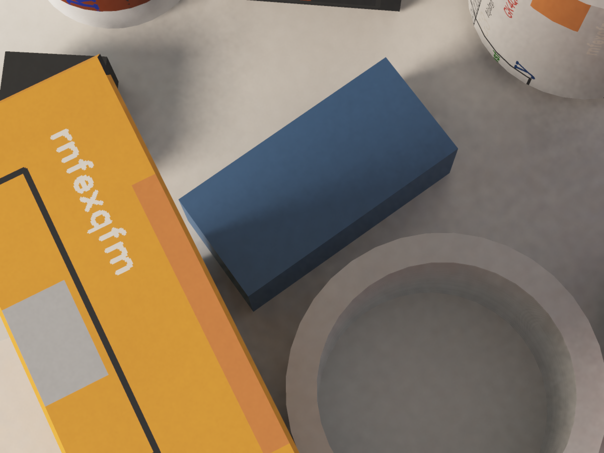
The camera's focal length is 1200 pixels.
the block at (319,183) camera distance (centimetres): 38.8
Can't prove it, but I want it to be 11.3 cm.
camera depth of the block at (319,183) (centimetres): 38.8
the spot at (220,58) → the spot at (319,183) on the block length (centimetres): 7.1
